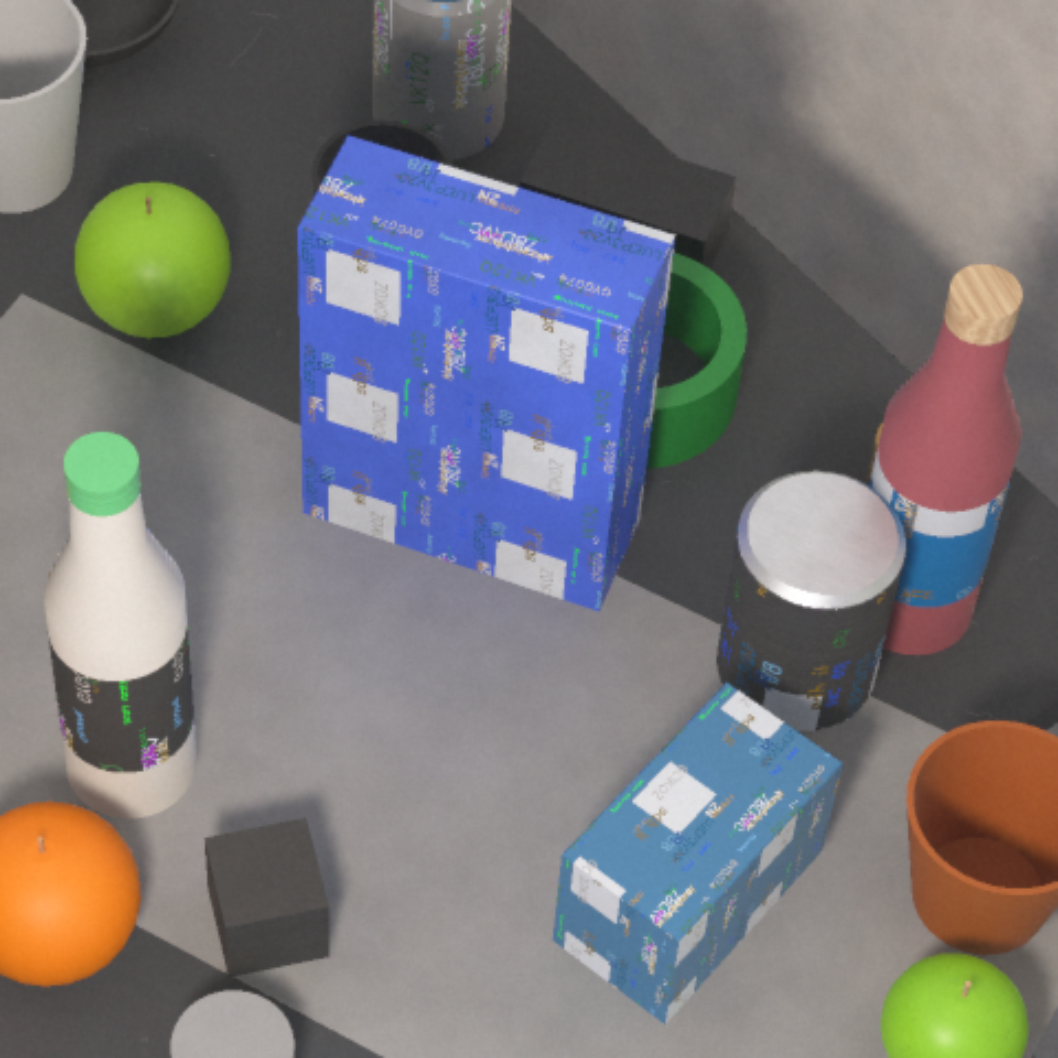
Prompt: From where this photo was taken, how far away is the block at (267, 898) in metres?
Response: 1.43 m

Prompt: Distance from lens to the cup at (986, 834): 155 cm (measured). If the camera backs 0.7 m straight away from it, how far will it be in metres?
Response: 2.25 m

